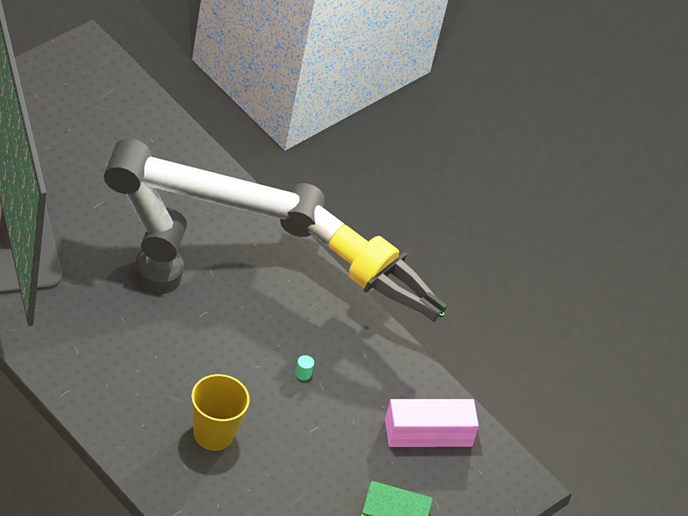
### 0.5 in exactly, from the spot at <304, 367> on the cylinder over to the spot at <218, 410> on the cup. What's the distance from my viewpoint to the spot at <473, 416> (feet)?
About 13.9 feet.

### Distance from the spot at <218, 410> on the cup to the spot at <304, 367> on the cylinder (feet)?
0.5 in can't be right. It looks like about 0.5 feet.

